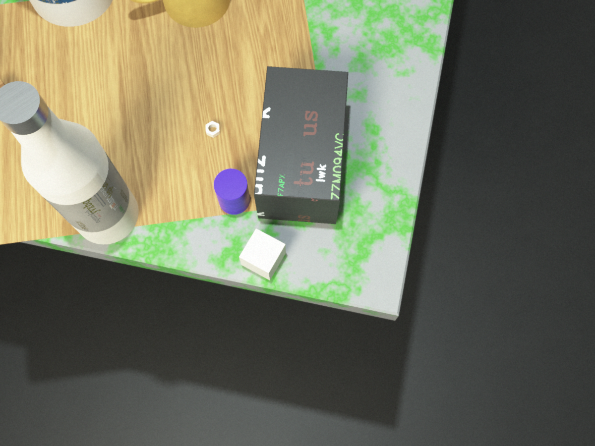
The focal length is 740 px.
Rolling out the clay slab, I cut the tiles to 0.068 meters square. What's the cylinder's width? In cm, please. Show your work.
Depth ≈ 65.1 cm
Edge pixels: (217, 196), (247, 187)
Span in the image = √((247 − 217)² + (196 − 187)²) = 31 px
Actual span = depth × span in the image / focal length = 65.1 × 31 / 740 = 2.7 cm
